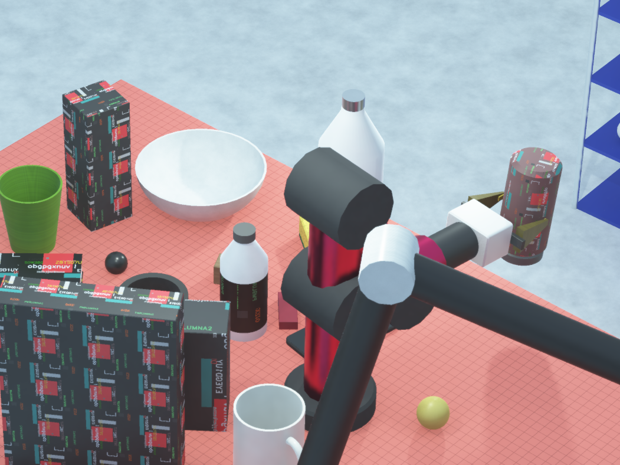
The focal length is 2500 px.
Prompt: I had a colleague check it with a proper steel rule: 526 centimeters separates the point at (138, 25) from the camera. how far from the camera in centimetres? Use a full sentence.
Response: The point at (138, 25) has a depth from the camera of 526 centimeters.

